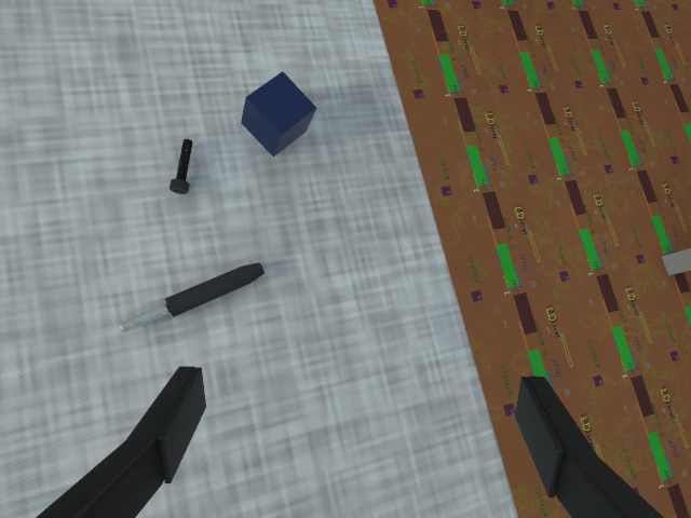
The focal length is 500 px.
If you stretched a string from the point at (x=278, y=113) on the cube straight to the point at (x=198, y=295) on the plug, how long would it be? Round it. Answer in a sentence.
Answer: It's about 8 cm.
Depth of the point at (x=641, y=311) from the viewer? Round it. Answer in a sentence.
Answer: Its depth is about 148 cm.
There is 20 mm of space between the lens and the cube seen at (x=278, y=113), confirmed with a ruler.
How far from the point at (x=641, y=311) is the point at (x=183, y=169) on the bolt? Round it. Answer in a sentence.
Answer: My estimate is 161 cm.
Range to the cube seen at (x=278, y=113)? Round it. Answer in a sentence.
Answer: That 20 mm doesn't fit this picture. I'd estimate 20 cm.
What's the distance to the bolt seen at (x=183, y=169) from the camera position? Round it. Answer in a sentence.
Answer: The depth is 20 cm.
